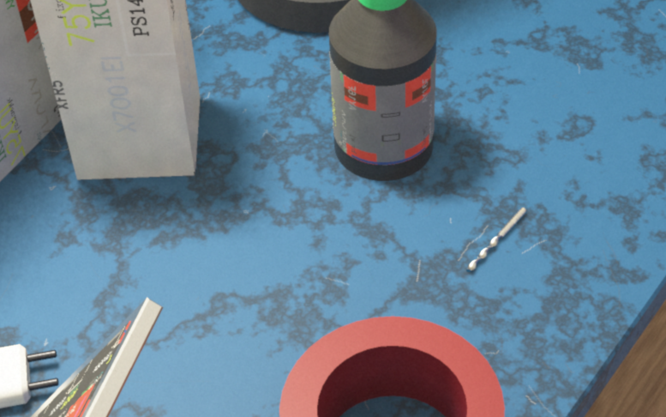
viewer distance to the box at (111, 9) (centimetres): 75.7
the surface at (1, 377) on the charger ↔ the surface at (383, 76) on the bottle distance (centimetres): 26.9
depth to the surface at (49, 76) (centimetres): 86.7
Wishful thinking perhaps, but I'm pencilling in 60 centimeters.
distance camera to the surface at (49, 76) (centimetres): 86.7
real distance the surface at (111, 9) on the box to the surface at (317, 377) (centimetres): 23.3
